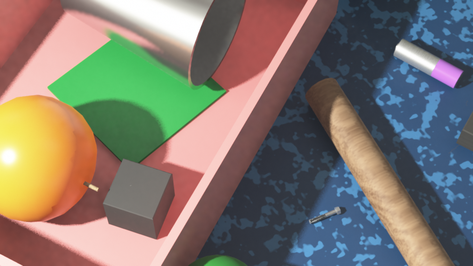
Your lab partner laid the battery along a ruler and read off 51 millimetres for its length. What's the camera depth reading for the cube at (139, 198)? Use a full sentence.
Along the camera's viewing axis, the cube at (139, 198) is 569 millimetres out.
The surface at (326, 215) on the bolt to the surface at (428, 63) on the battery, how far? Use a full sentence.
The direct distance between the surface at (326, 215) on the bolt and the surface at (428, 63) on the battery works out to 138 millimetres.
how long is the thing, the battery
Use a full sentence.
The span of the battery along its longest direction is 51 millimetres.
